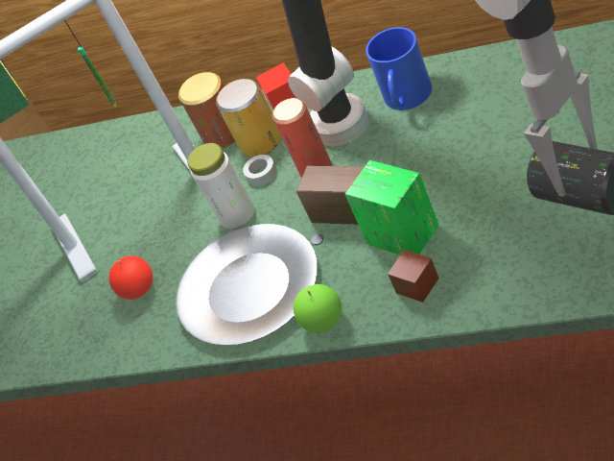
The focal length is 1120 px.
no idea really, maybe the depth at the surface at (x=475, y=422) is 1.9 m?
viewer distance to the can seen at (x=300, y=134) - 1.65 m
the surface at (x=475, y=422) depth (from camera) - 2.31 m
